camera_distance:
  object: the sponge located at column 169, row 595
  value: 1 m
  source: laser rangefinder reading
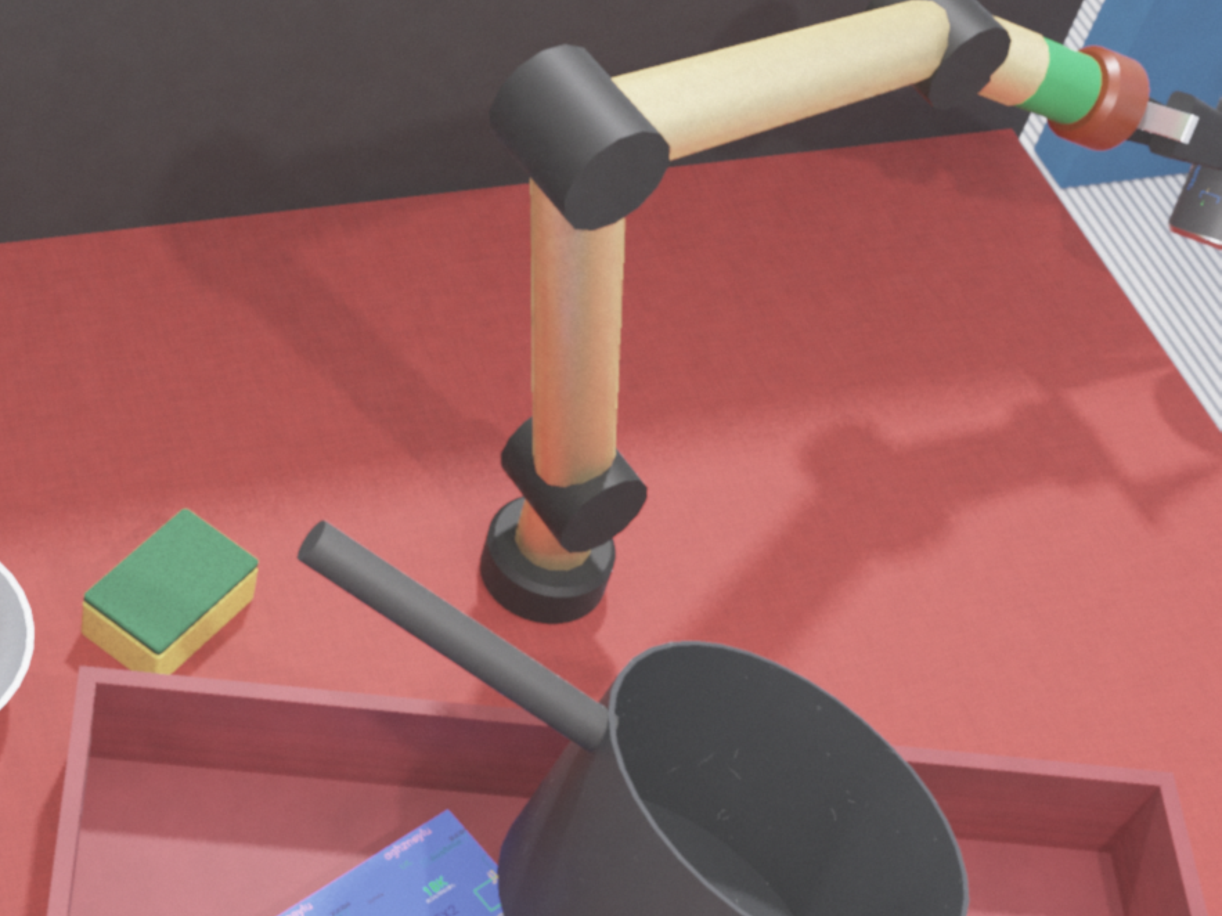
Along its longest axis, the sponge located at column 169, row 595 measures 0.07 m.
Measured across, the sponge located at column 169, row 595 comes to 0.05 m.
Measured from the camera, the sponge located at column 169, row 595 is 1 m away.
